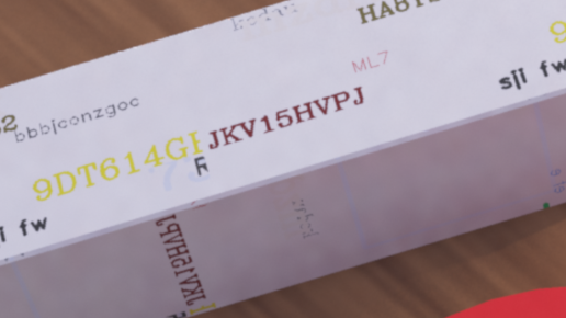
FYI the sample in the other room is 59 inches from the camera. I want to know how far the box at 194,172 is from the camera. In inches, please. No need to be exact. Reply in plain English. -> The camera is 30 inches from the box at 194,172.
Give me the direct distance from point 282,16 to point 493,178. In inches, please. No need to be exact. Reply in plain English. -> Around 2 inches.
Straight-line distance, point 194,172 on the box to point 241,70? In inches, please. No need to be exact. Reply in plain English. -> Roughly 1 inch in a straight line.
